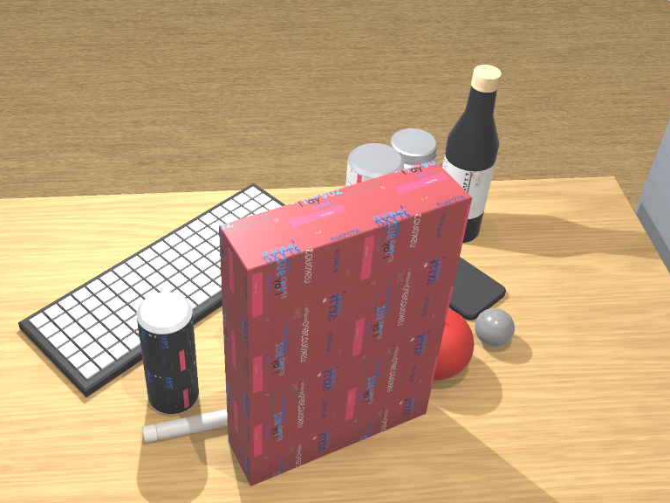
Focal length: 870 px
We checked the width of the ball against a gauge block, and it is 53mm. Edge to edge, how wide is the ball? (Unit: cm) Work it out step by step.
Physical span ≈ 5.3 cm (from the question)
So the width is 5.3 cm.
